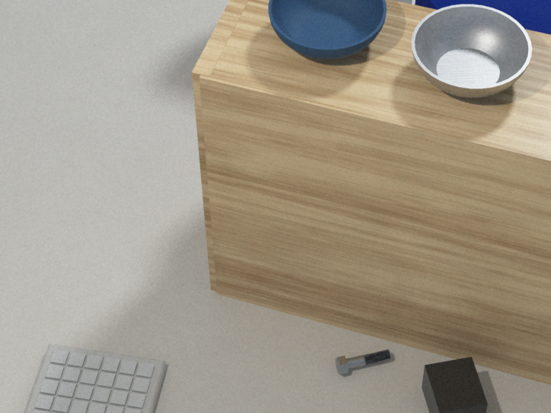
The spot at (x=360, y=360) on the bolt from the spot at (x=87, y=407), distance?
About 1 foot.
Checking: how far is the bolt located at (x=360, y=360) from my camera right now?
Depth: 4.8 feet.
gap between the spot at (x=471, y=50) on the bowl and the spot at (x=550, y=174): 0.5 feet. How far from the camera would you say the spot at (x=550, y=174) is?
Depth: 4 feet.
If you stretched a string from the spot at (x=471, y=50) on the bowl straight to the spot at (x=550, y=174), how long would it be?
You said it's 0.5 feet.
